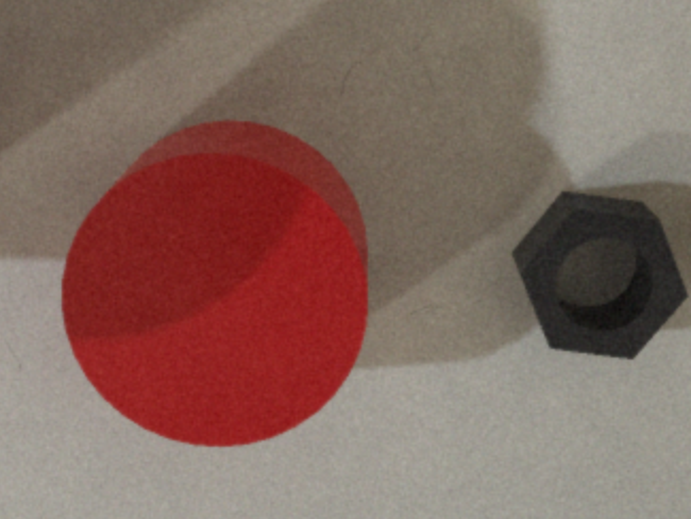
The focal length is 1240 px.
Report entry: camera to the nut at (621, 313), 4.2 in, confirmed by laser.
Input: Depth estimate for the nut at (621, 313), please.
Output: 4.2 in.
